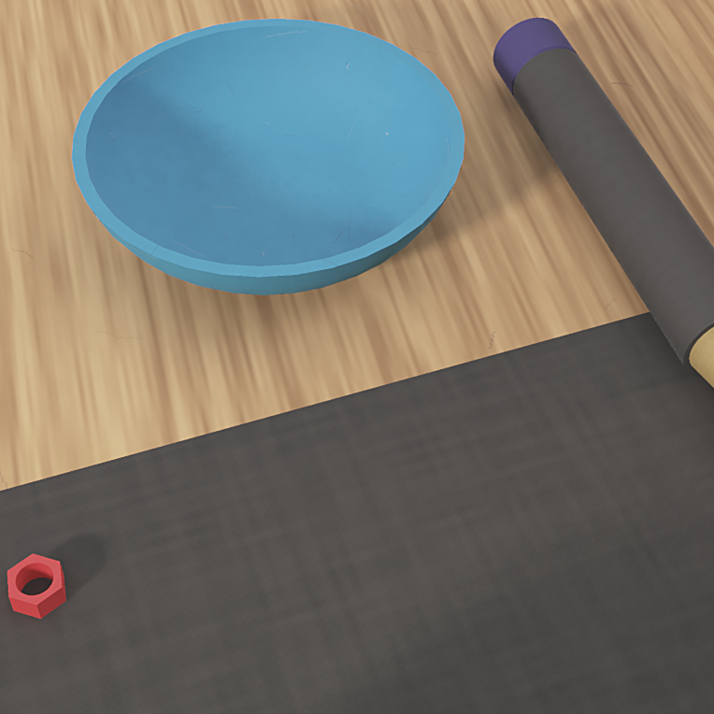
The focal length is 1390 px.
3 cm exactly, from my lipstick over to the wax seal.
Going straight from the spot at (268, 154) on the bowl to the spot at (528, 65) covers 6.7 cm.
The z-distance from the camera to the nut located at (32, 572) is 26.1 cm.
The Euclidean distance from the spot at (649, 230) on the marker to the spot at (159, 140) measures 11.7 cm.
